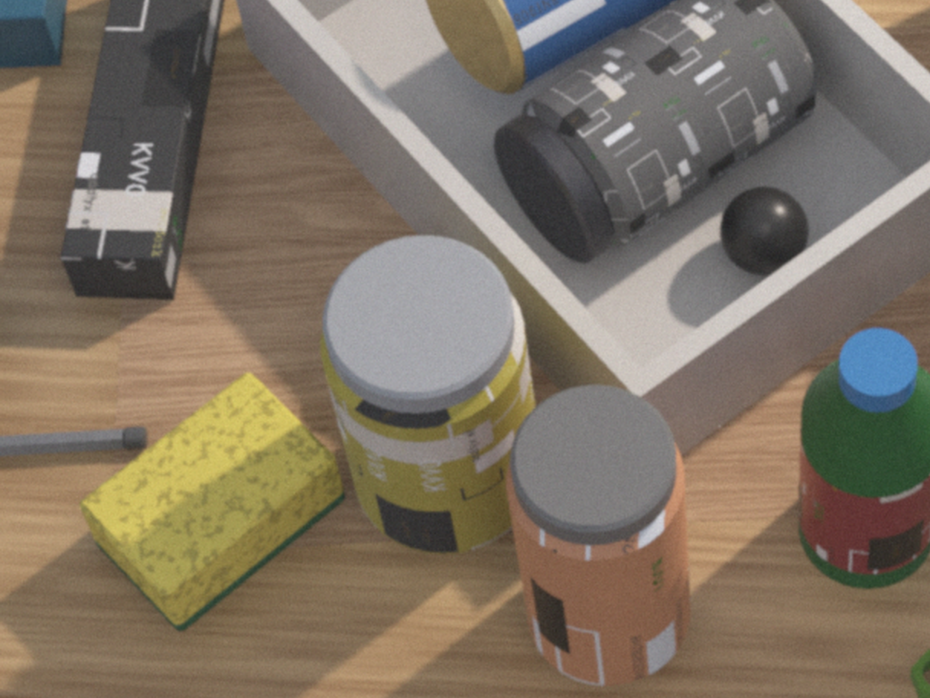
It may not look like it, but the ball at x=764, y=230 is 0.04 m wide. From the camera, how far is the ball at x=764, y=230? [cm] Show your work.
Real size = 4.0 cm (from the question)
Edge pixels: (732, 261), (793, 199)
Size in the image = sqrt((793 - 732)^2 + (261 - 199)^2) = 87 px
Focal length ≈ 2880 px
Distance = focal length * real size / size in the image = 2880 * 4.0 / 87 = 132.4 cm
